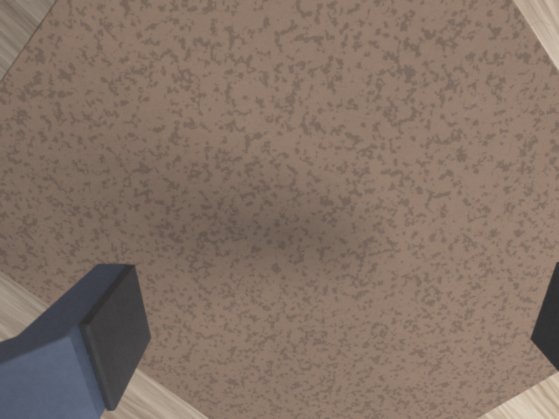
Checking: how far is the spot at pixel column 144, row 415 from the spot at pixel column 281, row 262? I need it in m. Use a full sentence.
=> The straight-line distance between the spot at pixel column 144, row 415 and the spot at pixel column 281, row 262 is 0.223 m.
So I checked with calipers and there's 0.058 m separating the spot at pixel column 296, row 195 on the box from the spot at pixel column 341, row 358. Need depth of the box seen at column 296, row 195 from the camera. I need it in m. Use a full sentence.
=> Seen from the camera, the box seen at column 296, row 195 lies at a depth of 0.092 m.
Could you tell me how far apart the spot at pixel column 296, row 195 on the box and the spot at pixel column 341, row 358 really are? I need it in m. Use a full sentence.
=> Between the spot at pixel column 296, row 195 on the box and the spot at pixel column 341, row 358, the distance is 0.058 m.
